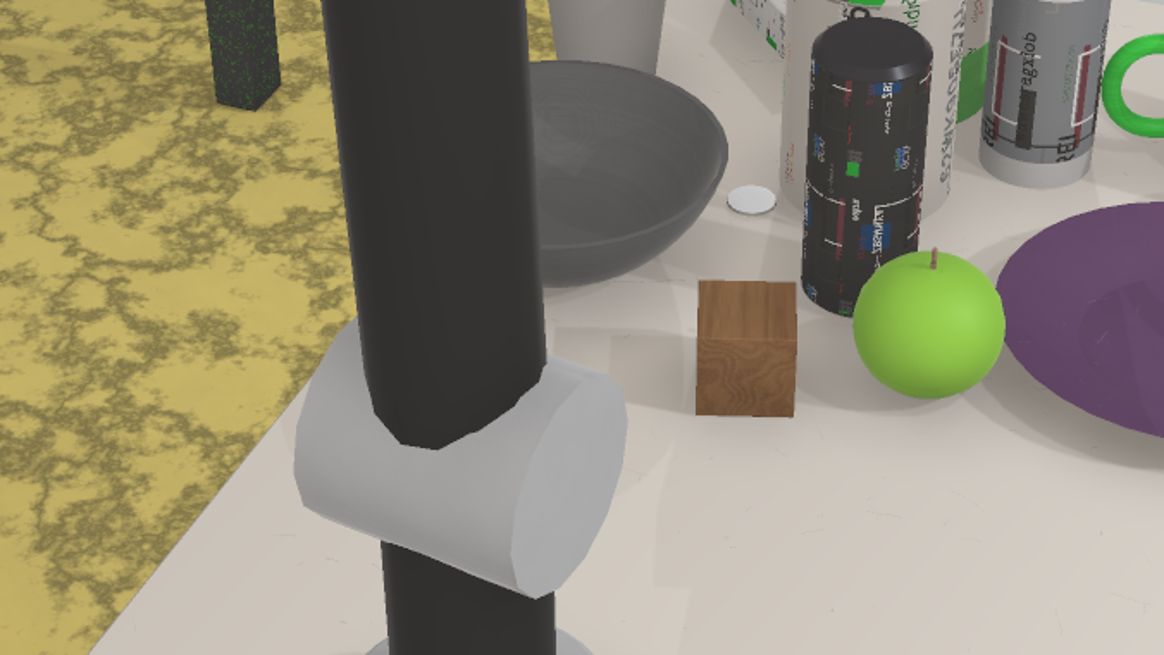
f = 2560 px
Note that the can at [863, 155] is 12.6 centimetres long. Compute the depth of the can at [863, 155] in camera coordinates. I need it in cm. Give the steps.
True size = 12.6 cm, as given
Edge pixels: (859, 293), (874, 17)
Apparent size = √((874 - 859)² + (293 - 17)²) = 276 px
Distance from the camera = focal length · true size / apparent size = 2560 · 12.6 / 276 = 116.9 cm
